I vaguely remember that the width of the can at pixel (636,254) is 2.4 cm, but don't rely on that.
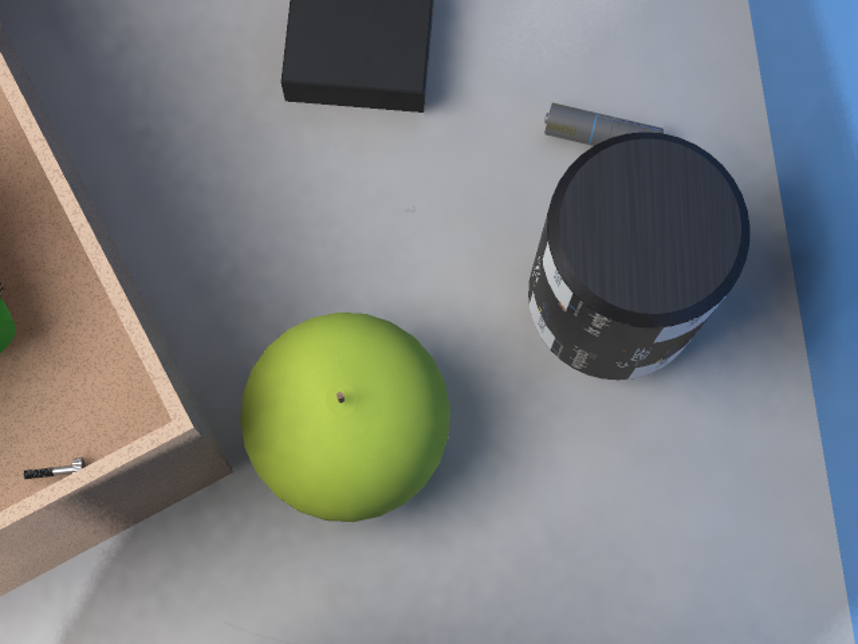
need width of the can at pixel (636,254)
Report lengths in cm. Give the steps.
Distance ≈ 57.1 cm
Opposite edges: (543, 231), (733, 284)
Size in pixels = √((733 − 543)² + (284 − 231)²) = 197 px
Focal length ≈ 1580 px
Physical size = distance × size in pixels ÷ focal length = 57.1 × 197 ÷ 1580 = 7.1 cm
